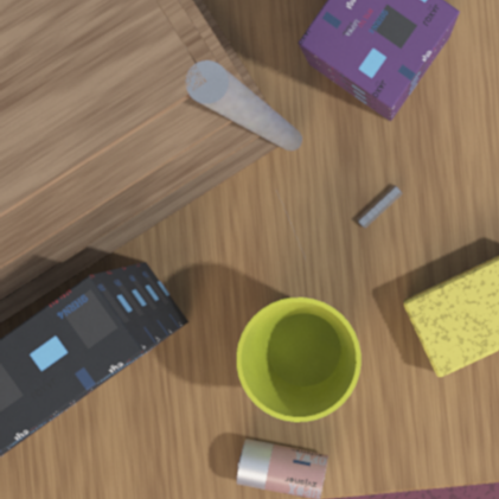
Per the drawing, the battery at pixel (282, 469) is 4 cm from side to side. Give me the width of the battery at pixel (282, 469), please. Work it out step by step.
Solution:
True size ≈ 4.0 cm, as given
Answer: 4.0 cm
